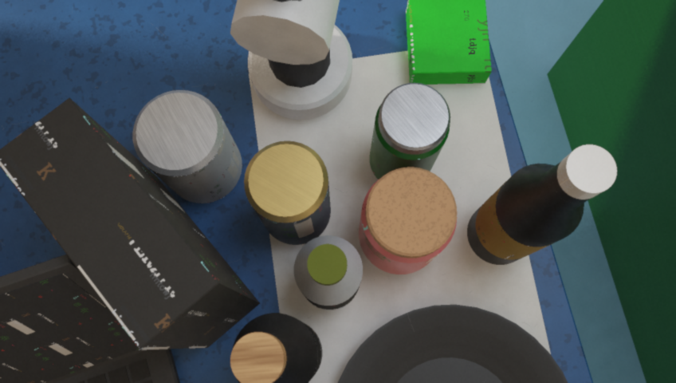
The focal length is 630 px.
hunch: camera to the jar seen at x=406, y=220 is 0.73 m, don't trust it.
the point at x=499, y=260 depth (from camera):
0.57 m
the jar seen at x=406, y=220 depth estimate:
0.49 m
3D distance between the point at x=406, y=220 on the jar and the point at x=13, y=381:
0.36 m
